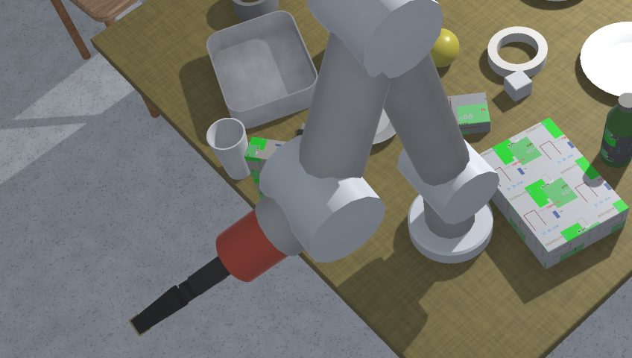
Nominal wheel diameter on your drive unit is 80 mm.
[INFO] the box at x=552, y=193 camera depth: 1425 mm
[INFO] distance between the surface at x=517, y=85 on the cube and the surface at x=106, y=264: 1368 mm
